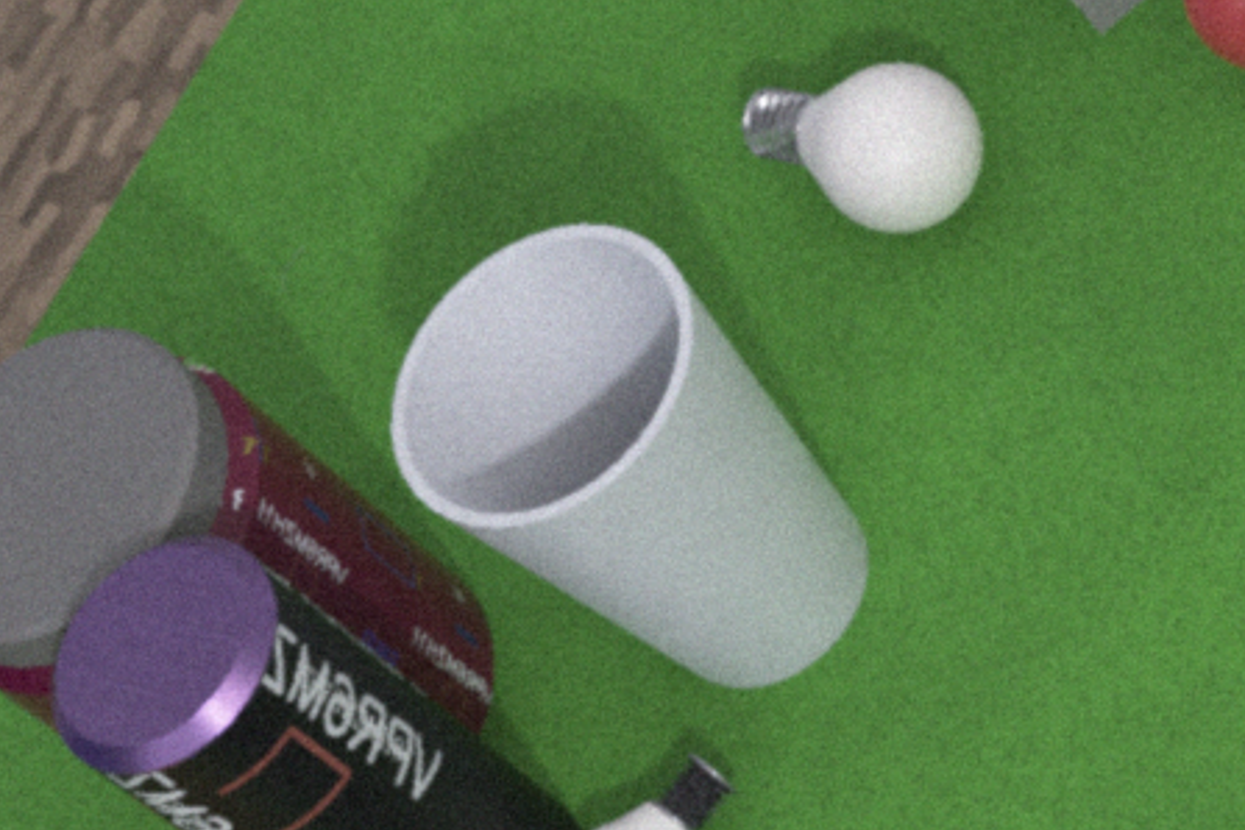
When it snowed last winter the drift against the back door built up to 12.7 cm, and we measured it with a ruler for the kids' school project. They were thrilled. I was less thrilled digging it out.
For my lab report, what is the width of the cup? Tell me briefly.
Maybe 6.3 cm.

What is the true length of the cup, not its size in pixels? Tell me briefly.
It measures roughly 11.2 cm.

